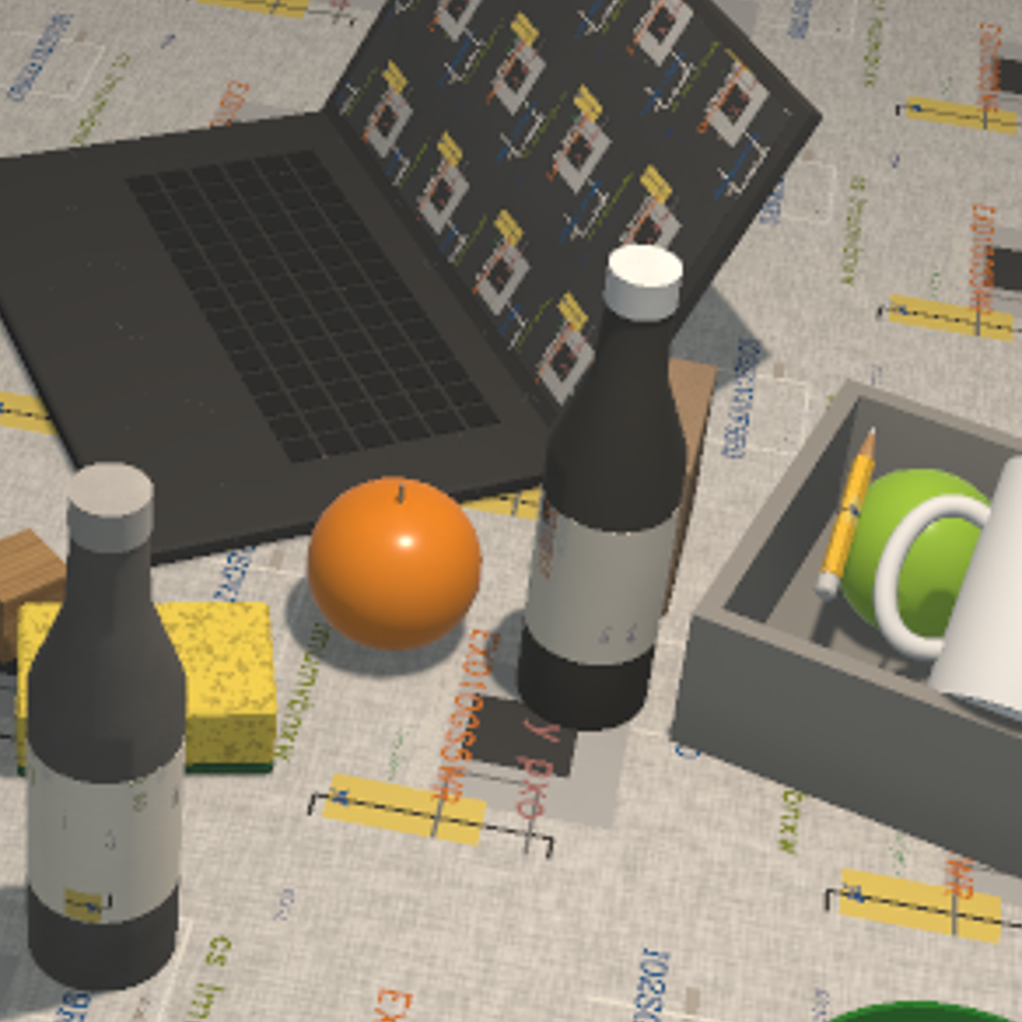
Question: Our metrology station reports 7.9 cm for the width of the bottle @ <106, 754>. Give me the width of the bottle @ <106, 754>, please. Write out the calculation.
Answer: Physical size = 7.9 cm (as stated)
Answer: 7.9 cm
